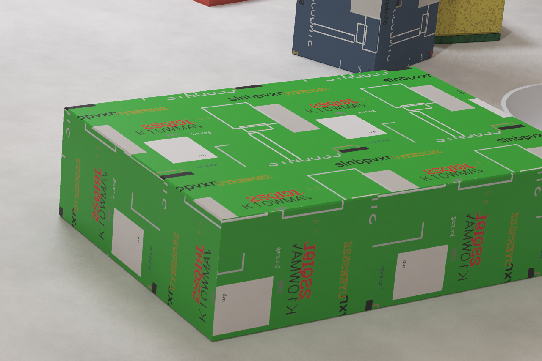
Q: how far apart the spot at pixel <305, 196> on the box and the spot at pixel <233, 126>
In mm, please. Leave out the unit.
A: 99
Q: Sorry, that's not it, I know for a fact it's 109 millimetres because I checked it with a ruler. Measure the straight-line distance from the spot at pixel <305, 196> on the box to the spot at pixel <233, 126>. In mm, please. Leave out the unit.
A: 109
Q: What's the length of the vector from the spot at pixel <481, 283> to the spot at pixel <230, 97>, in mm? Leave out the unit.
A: 192
